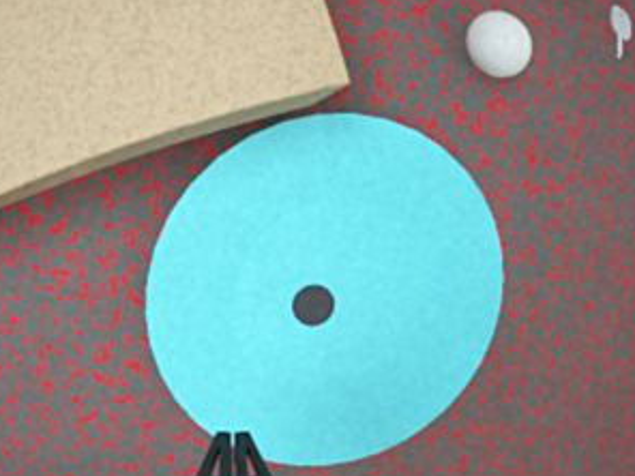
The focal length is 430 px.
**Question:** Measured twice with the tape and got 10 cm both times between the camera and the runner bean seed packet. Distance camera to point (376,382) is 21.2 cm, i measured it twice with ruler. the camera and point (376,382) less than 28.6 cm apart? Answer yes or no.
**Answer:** Yes

